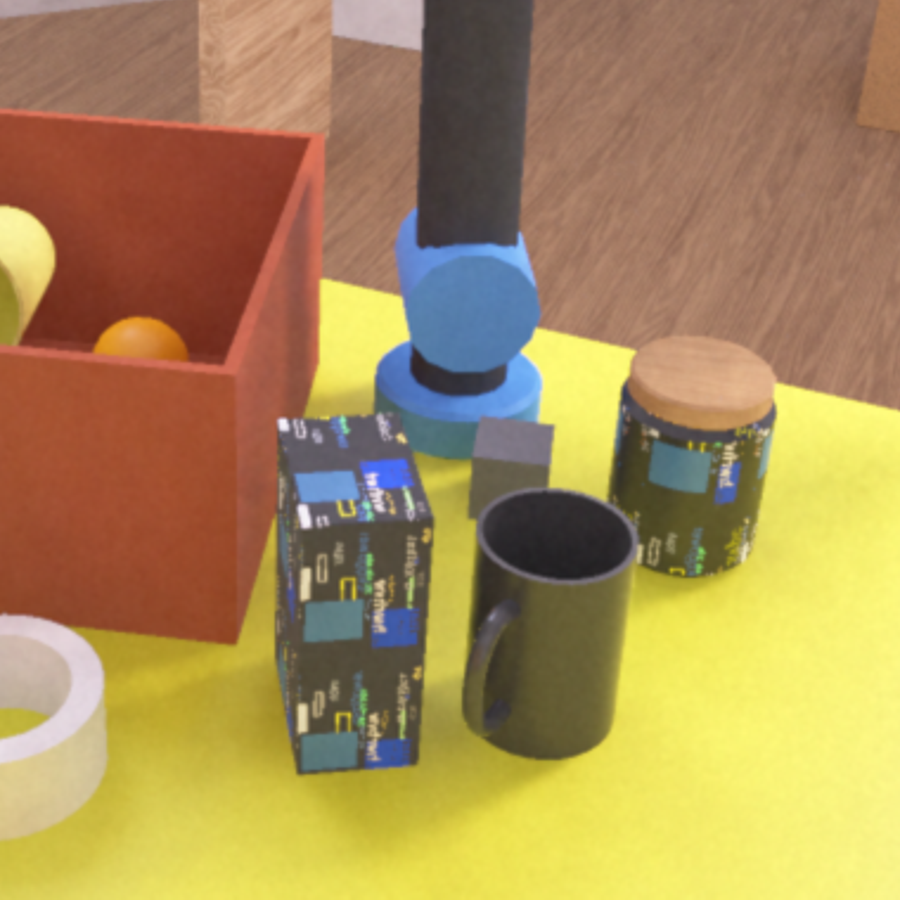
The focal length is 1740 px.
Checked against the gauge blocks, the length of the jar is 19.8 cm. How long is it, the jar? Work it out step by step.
Real size = 19.8 cm (your figure)
No estimate is needed, so the answer is 19.8 cm.
